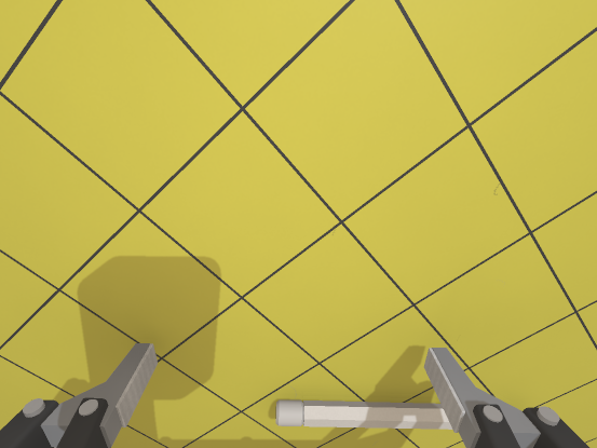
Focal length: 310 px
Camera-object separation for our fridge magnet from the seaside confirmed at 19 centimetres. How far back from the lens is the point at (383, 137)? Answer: 8.6 centimetres.
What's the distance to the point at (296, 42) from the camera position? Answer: 7.6 centimetres.
